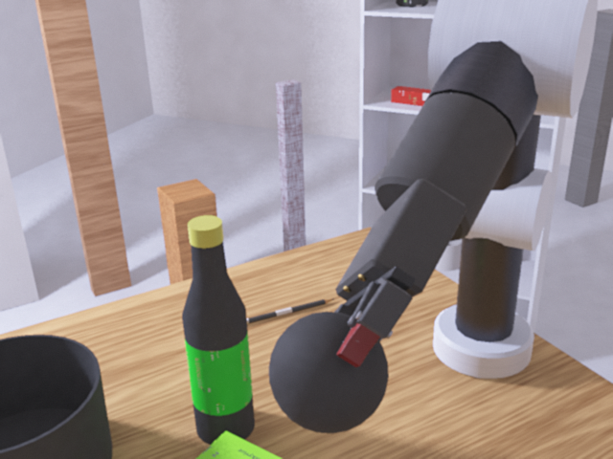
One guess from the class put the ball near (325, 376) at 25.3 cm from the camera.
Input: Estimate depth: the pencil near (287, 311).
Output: Roughly 88.3 cm.
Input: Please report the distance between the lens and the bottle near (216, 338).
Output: Roughly 62 cm.
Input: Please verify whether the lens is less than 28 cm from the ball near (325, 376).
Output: No.
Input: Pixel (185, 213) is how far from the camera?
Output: Roughly 224.5 cm.
